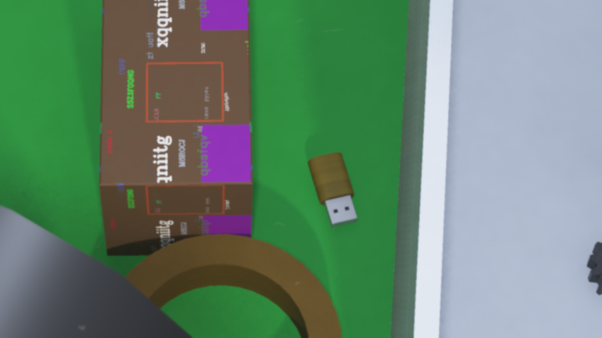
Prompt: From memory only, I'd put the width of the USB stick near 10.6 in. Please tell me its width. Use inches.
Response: approx. 0.6 in

